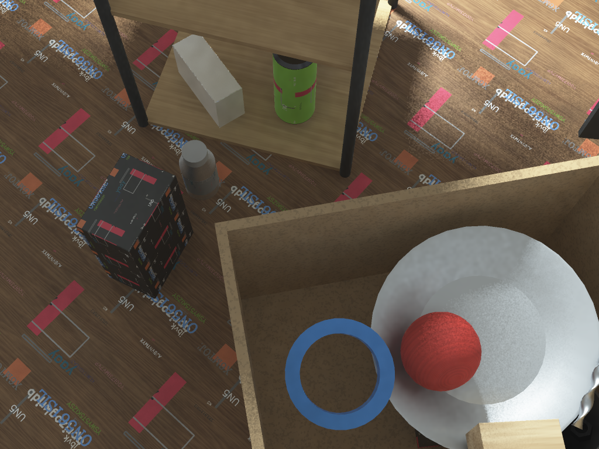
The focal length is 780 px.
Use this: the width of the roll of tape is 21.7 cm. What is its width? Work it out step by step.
Actual span ~ 21.7 cm (as stated)
There's nothing to calculate: the width is 21.7 cm.
